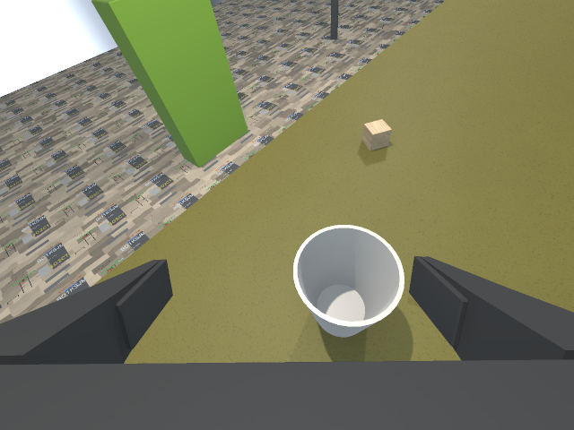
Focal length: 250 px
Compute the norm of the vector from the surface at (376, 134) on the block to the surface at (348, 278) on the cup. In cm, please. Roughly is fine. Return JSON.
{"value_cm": 22}
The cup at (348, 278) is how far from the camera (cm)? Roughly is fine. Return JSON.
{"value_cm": 24}
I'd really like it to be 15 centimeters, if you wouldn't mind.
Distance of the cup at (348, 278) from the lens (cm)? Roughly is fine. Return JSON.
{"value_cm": 24}
